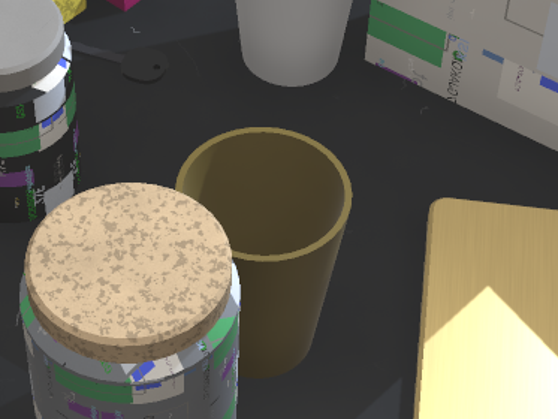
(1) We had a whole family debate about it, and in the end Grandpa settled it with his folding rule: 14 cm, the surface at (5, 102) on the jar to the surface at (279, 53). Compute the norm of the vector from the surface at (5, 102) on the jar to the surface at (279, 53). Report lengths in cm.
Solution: Taking depth into account, the surface at (5, 102) on the jar and the surface at (279, 53) are 14 cm apart.
